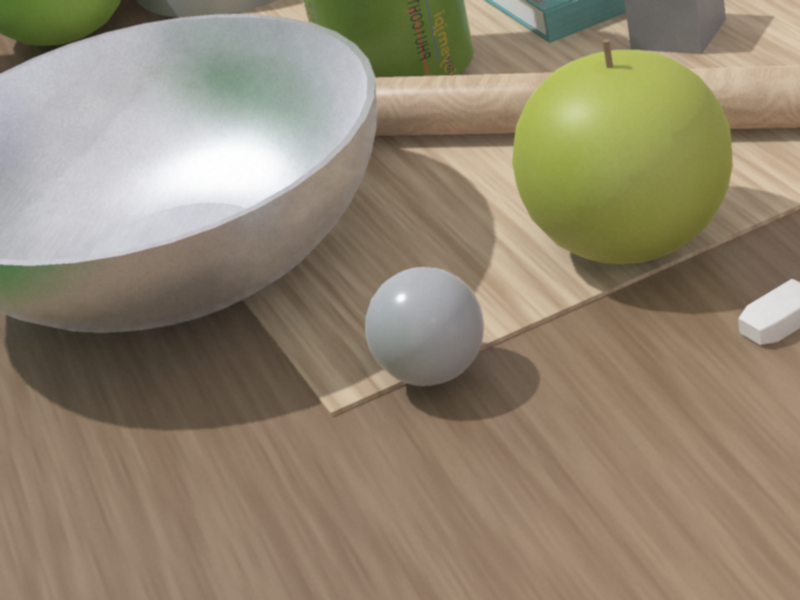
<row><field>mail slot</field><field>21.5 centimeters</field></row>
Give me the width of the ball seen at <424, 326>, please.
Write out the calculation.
Distance: about 57.5 cm
Endpoints: (365, 326), (483, 326)
Size in the image = 483 - 365 = 118 px
Focal length: about 1720 px
Actual size = distance * size in the image / focal length = 57.5 * 118 / 1720 = 3.9 cm
